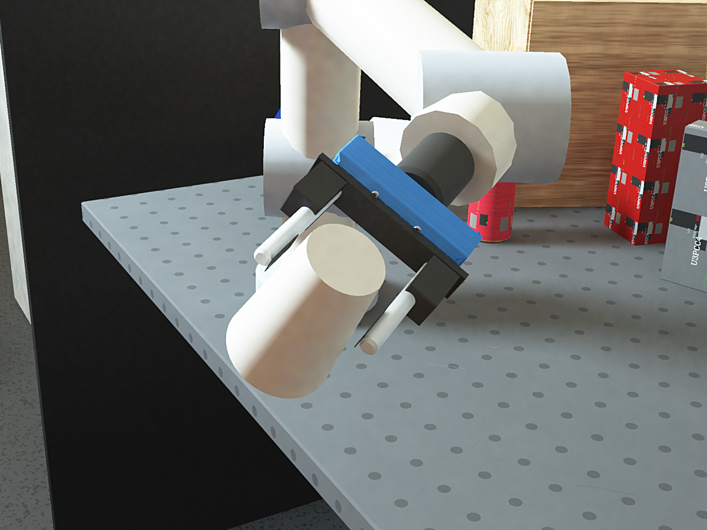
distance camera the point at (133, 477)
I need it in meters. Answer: 1.9 meters
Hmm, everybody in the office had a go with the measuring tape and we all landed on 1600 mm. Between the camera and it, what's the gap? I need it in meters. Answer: 1.6 meters
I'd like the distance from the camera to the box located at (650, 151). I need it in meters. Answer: 0.981 meters
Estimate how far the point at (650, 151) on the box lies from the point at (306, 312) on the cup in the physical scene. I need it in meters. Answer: 0.624 meters
